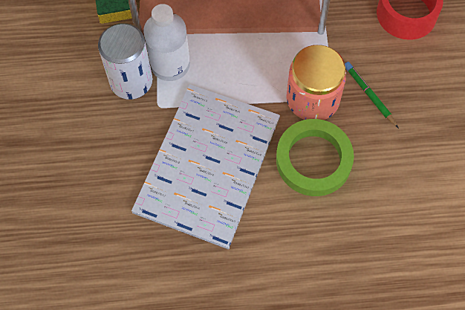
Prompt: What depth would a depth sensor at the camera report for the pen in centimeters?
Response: 118.5 cm

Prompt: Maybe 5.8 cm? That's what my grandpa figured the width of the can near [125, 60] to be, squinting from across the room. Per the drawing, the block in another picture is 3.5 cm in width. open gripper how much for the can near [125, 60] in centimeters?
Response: 6.3 cm

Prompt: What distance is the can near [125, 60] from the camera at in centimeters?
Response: 108.8 cm

